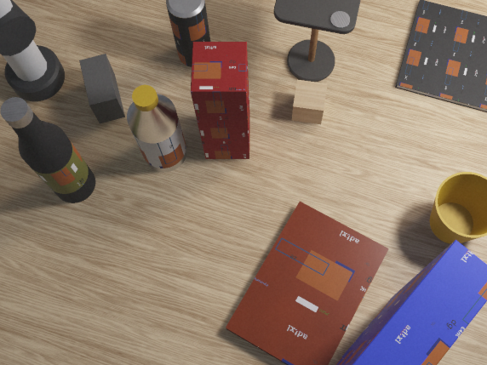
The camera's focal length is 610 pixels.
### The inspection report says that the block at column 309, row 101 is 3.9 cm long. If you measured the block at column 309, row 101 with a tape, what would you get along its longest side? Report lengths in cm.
3.9 cm

